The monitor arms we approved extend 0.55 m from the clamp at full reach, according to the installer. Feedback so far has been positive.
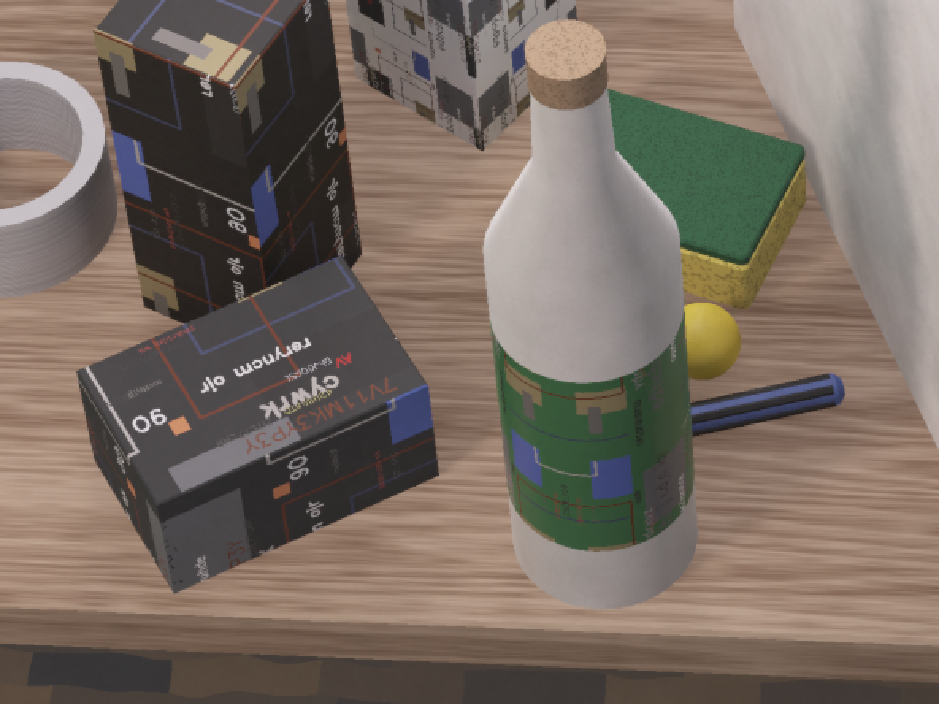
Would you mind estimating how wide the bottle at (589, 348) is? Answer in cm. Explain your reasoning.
Distance ≈ 200.2 cm
Edges: (491, 320), (684, 307)
Span in pixels = √((684 - 491)² + (320 - 307)²) = 193 px
Focal length ≈ 5190 px
Actual span = distance × span in pixels / focal length = 200.2 × 193 / 5190 = 7.4 cm
